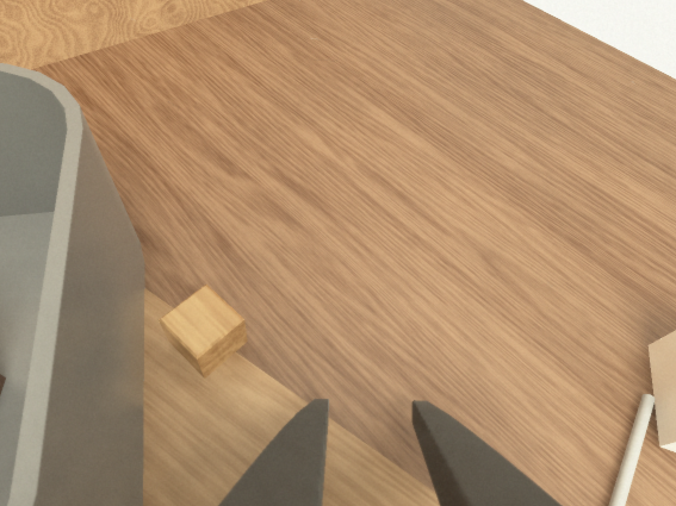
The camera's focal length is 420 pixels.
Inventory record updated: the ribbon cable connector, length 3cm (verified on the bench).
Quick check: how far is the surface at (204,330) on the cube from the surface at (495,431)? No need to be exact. approx. 11cm
